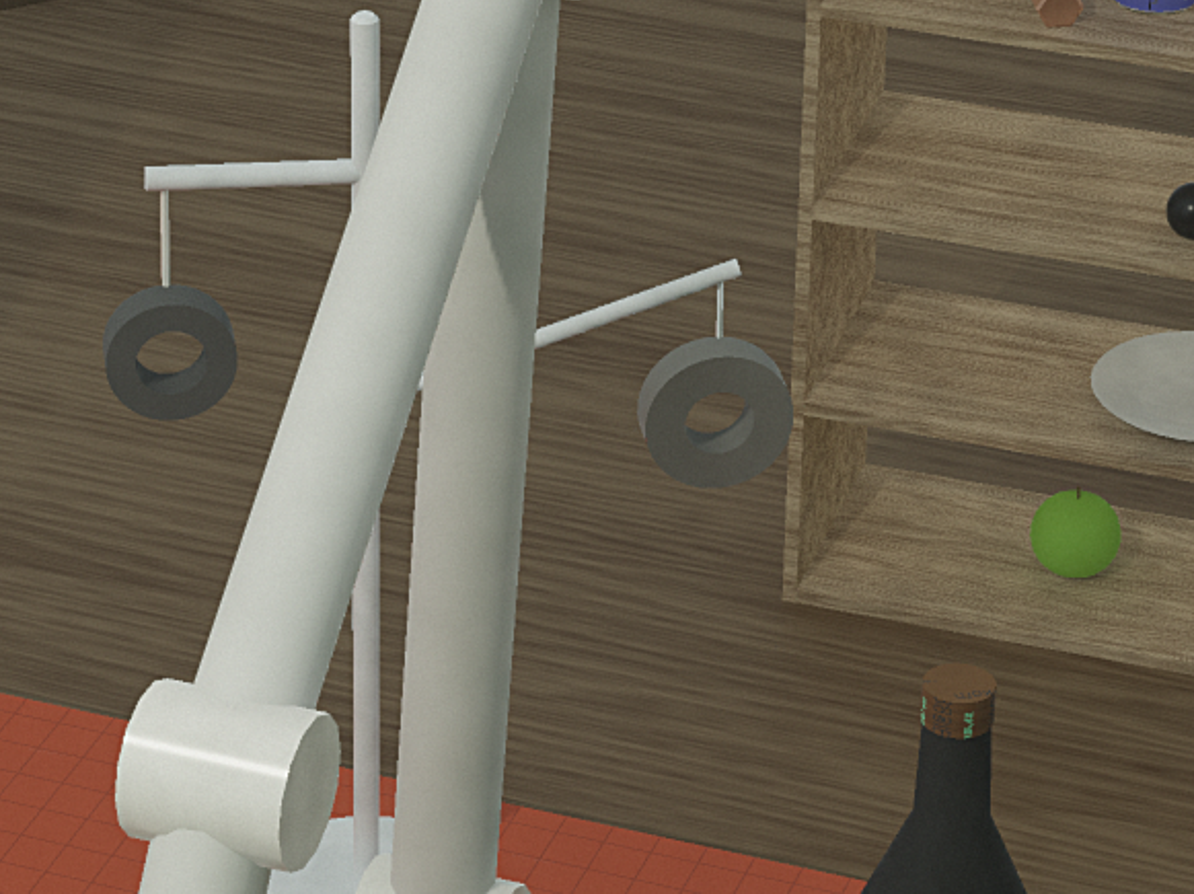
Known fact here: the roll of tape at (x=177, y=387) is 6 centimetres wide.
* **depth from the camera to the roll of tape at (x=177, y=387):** 246 centimetres.
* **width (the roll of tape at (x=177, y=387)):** 6 centimetres.
